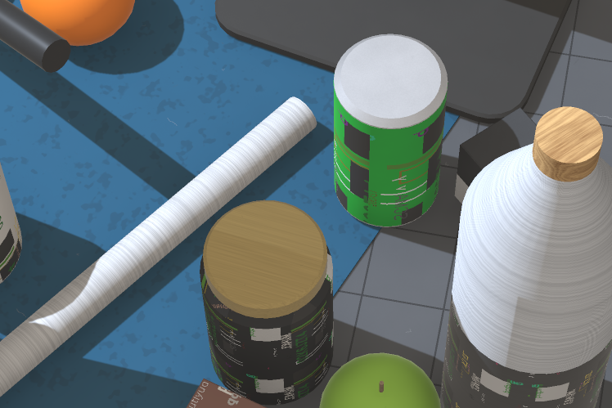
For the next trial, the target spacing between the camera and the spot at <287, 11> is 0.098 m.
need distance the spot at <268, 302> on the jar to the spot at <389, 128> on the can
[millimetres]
Around 134 mm
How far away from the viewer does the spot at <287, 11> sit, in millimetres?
Around 1228 mm
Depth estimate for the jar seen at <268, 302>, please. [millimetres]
Around 988 mm
